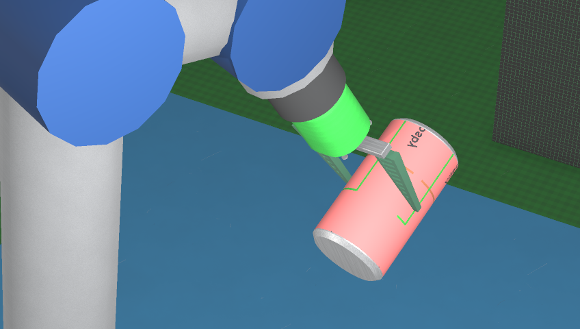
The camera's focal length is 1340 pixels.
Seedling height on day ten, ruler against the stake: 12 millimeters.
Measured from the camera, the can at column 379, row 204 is 1046 millimeters away.
